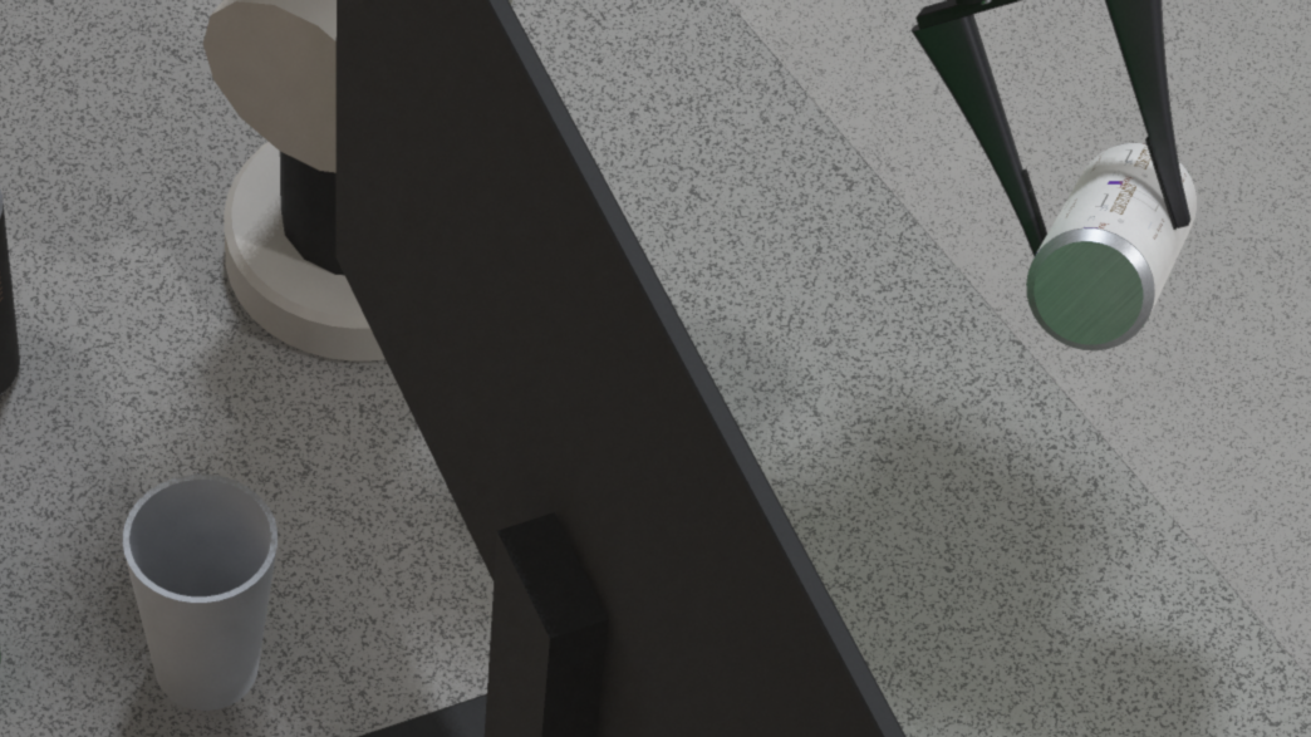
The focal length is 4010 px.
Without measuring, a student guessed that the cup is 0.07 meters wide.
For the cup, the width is 0.06 meters.
